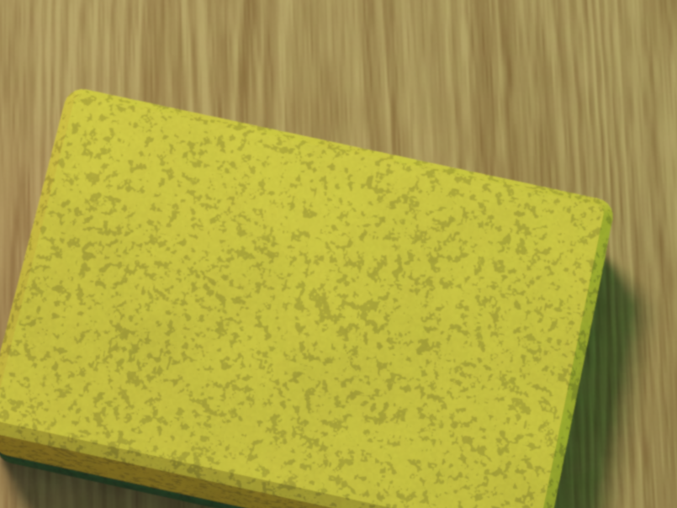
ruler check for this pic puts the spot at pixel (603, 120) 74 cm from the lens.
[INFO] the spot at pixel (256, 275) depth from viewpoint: 69.2 cm.
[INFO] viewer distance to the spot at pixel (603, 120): 74 cm.
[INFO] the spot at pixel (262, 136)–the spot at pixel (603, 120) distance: 9.2 cm.
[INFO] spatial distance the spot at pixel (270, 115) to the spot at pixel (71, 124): 5.9 cm.
